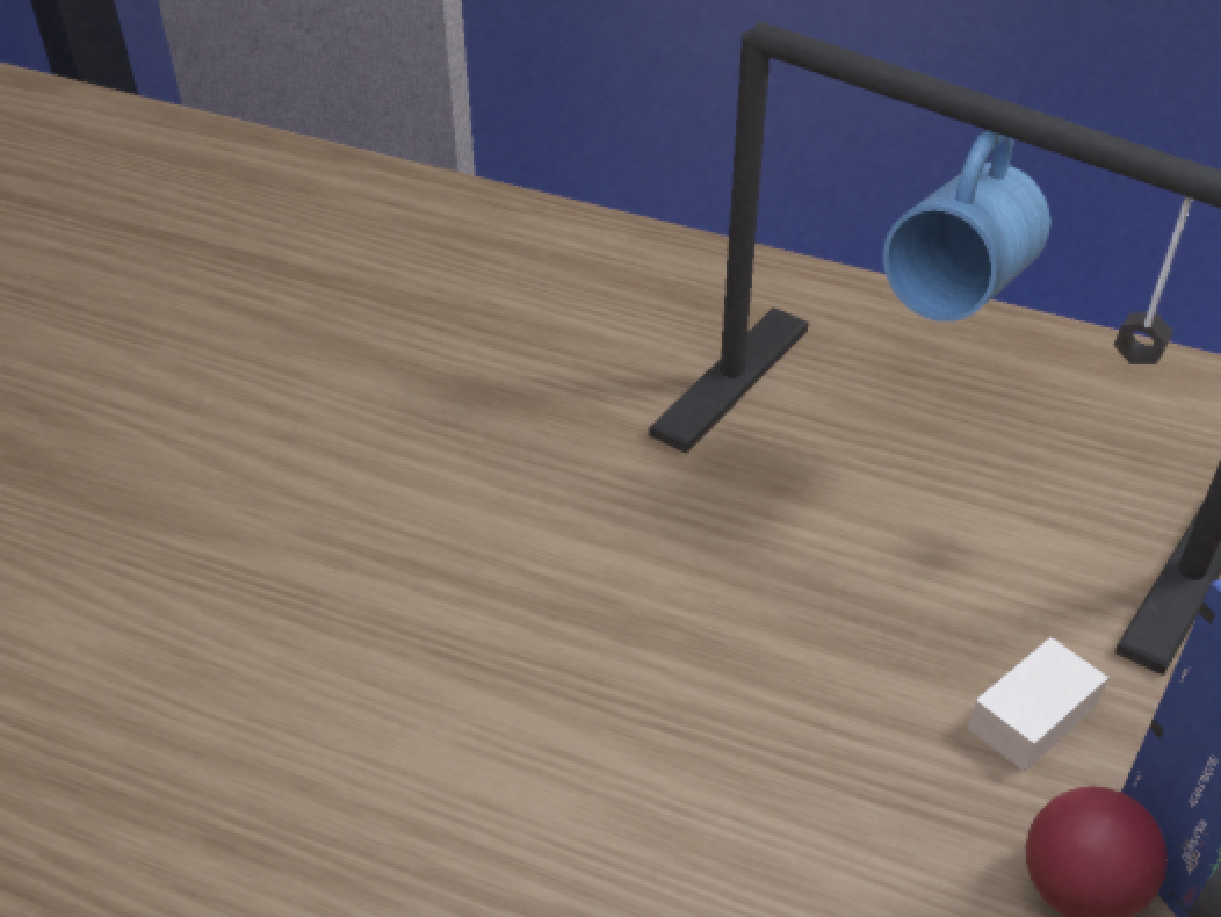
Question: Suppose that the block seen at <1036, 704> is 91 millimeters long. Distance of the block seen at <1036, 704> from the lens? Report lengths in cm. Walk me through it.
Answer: Physical span = 9.1 cm (as stated)
Edges: (990, 744), (1082, 662)
Apparent span = √((1082 - 990)² + (744 - 662)²) = 123 px
Focal length ≈ 1470 px
Distance = focal length · physical span / apparent span = 1470 · 9.1 / 123 = 108.8 cm
